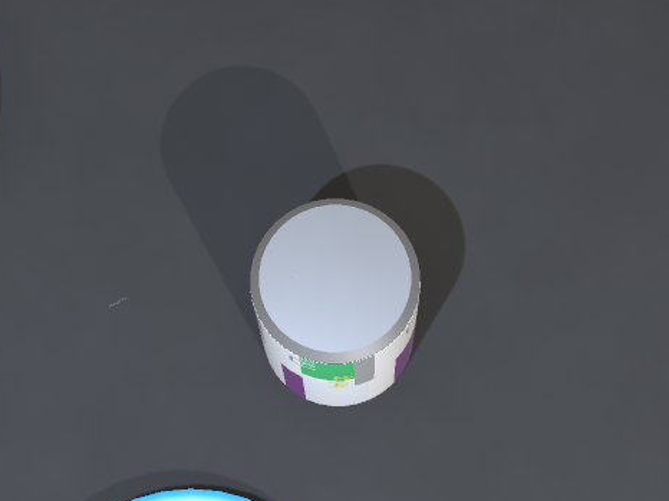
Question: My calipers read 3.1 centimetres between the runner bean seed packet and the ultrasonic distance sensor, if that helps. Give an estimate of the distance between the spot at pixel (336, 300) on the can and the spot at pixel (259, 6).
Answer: about 21.9 centimetres

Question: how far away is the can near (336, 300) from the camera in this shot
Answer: about 74.8 centimetres

